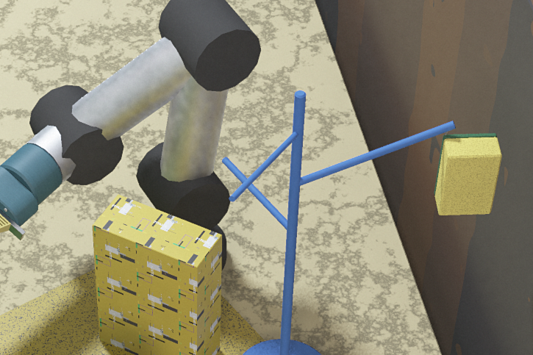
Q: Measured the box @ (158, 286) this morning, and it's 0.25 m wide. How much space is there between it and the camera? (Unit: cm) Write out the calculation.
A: Real span = 25.0 cm (your figure)
Endpoints: (95, 263), (220, 312)
Span in pixels = sqrt((220 - 95)^2 + (312 - 263)^2) = 134 px
Focal length ≈ 1640 px
Depth = focal length * real span / span in pixels = 1640 * 25.0 / 134 = 306.0 cm
